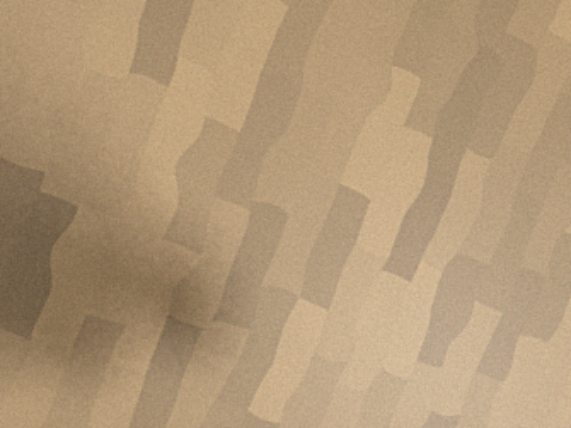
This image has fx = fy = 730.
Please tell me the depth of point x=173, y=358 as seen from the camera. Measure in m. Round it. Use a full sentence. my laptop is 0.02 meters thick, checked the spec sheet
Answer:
Point x=173, y=358 sits 0.18 meters from the camera.
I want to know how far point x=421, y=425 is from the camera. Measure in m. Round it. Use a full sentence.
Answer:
Seen from the camera, point x=421, y=425 lies at a depth of 0.19 meters.
